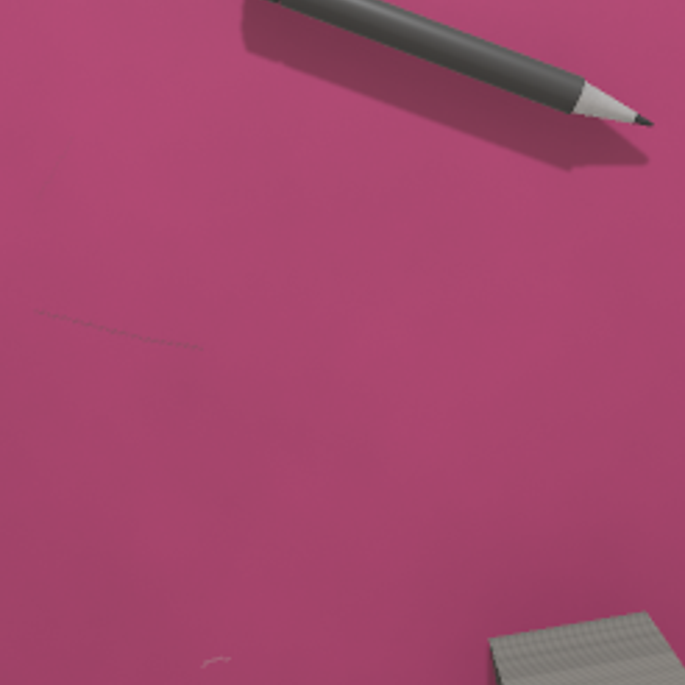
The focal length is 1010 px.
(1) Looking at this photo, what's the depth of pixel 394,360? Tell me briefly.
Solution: About 21.9 centimeters.
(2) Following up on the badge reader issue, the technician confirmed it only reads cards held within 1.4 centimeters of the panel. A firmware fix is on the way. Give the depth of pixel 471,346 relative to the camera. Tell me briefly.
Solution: Somewhere near 21.8 centimeters.
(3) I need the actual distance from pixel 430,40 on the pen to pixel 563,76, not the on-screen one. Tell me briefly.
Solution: It comes to 2.7 centimeters.
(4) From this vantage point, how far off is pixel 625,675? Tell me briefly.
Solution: I'd say 20.5 centimeters.
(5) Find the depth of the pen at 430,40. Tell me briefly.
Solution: That's 19.9 centimeters.
